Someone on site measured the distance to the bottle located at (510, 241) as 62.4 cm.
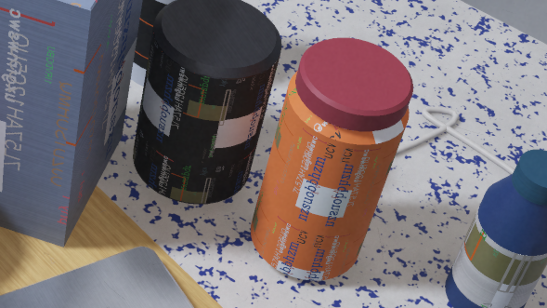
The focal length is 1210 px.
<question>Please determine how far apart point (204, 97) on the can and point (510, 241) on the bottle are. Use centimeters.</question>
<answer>Around 17.5 cm.</answer>
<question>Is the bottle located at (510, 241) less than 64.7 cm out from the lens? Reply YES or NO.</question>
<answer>YES.</answer>
